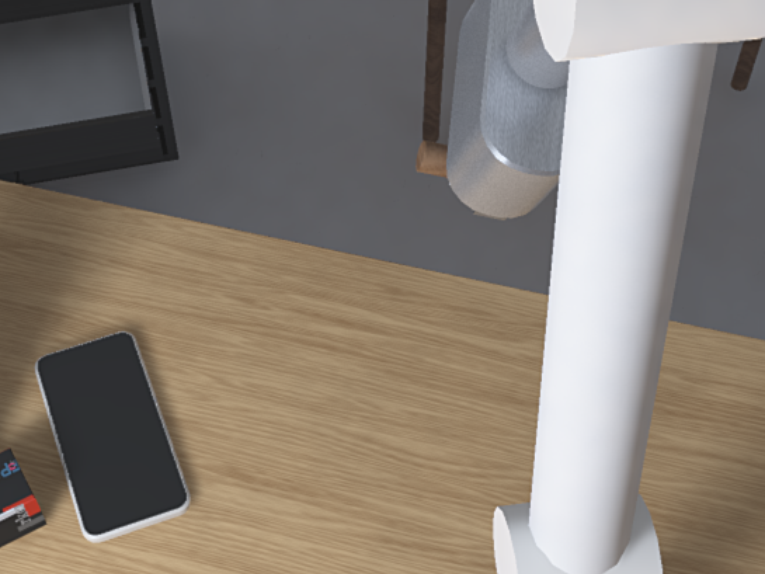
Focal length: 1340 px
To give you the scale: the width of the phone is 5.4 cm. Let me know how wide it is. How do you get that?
True size ≈ 5.4 cm, as given
There's nothing to calculate: the width is 5.4 cm.
